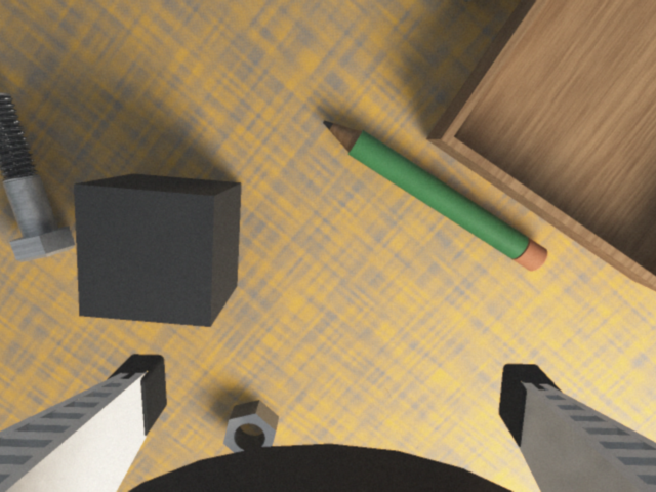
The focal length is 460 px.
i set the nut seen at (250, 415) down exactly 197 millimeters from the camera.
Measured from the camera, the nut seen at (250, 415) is 197 millimeters away.
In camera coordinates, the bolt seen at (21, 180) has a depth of 171 millimeters.
